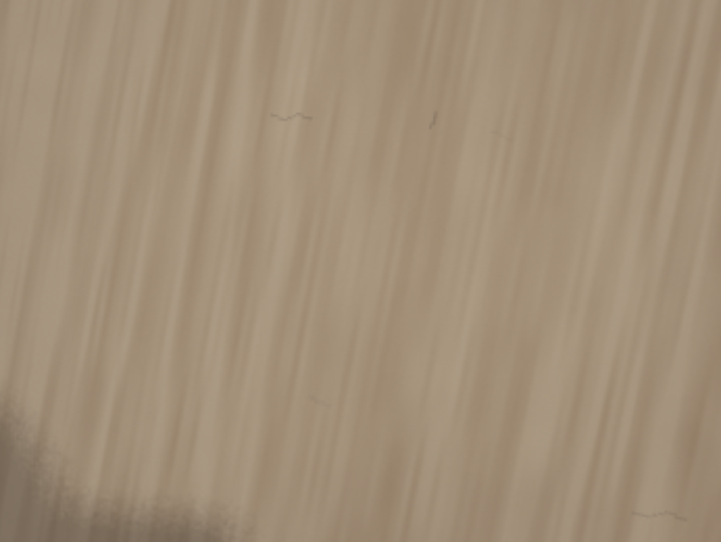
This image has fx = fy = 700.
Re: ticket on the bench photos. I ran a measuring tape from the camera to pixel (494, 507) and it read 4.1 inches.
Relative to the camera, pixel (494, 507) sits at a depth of 4.1 inches.
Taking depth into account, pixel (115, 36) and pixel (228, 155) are 1.1 inches apart.
